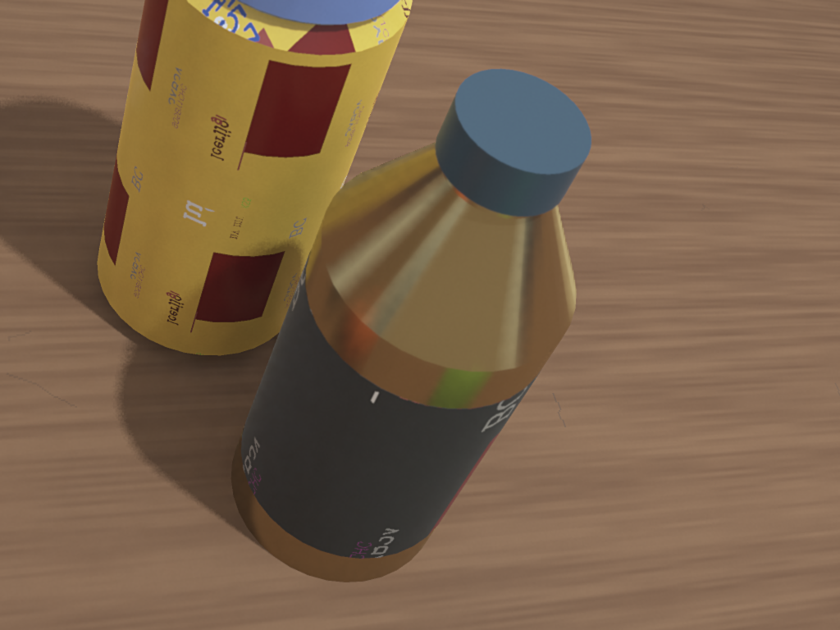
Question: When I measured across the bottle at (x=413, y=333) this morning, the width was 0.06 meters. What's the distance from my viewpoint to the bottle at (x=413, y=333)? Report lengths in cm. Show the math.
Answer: Real span = 6.0 cm, as given
Opposite edges: (309, 253), (525, 394)
Span in pixels = √((525 − 309)² + (394 − 253)²) = 258 px
Focal length ≈ 1270 px
Depth = focal length × real span / span in pixels = 1270 × 6.0 / 258 = 29.5 cm
